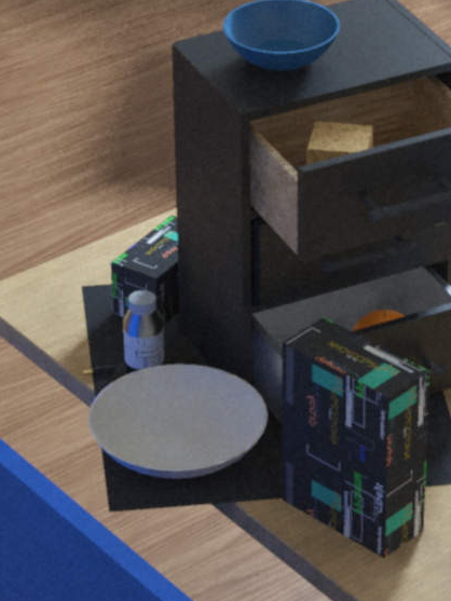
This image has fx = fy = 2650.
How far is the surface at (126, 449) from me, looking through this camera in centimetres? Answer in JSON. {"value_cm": 286}
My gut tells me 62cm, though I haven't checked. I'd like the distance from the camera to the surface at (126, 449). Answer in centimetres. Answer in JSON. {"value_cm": 286}
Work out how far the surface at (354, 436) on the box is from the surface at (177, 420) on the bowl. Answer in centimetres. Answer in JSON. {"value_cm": 31}
